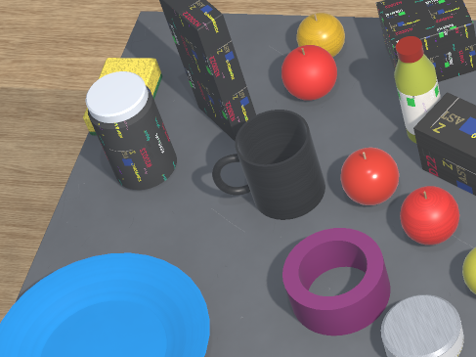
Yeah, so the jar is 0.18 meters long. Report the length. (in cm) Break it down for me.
True size = 18.0 cm (as stated)
No estimate is needed, so the answer is 18.0 cm.
